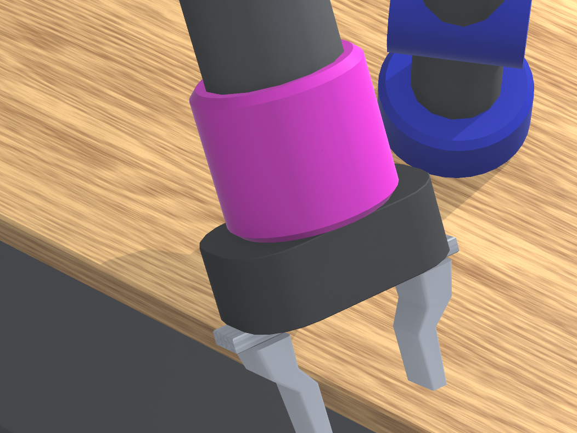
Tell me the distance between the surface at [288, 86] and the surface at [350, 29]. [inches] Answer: Close to 22.1 inches.
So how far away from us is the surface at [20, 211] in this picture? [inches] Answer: It's 49.8 inches away.
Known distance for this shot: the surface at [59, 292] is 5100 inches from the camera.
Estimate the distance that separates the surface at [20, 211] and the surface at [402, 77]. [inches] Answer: approx 8.8 inches
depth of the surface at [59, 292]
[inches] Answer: That 5100 inches doesn't fit this picture. I'd estimate 90.8 inches.
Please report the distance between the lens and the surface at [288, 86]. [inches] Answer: It's roughly 30.2 inches from the lens.
